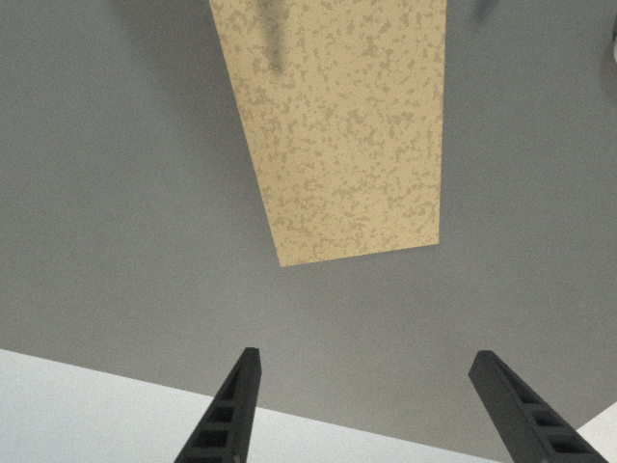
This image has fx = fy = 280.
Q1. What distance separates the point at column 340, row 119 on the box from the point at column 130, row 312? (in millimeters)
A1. Around 262 mm, point to point.

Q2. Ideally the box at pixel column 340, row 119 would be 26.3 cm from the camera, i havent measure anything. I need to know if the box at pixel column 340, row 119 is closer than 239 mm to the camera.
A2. Yes.

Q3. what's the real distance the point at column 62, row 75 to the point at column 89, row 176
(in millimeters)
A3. Looks like 66 mm.

